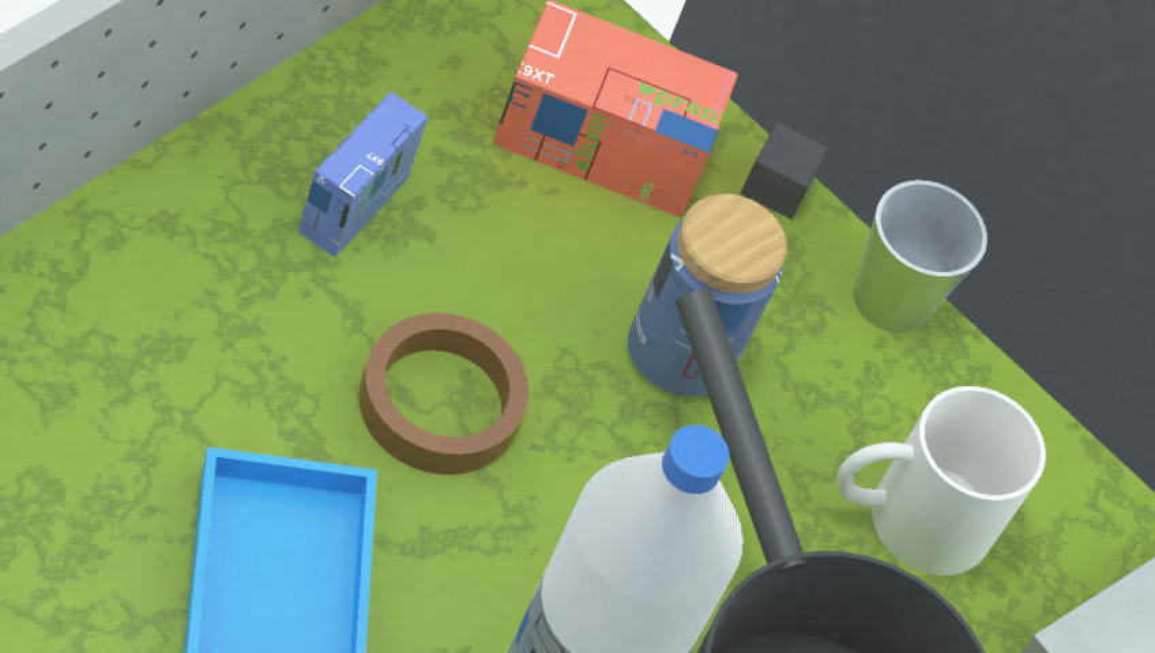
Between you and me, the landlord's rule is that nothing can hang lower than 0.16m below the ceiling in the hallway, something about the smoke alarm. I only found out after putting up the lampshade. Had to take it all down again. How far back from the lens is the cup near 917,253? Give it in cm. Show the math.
True size ≈ 9.7 cm
Endpoints: (858, 308), (961, 196)
Size in the image = √((961 - 858)² + (308 - 196)²) = 152 px
Focal length ≈ 3060 px
Depth = focal length × true size / size in the image = 3060 × 9.7 / 152 = 195.3 cm
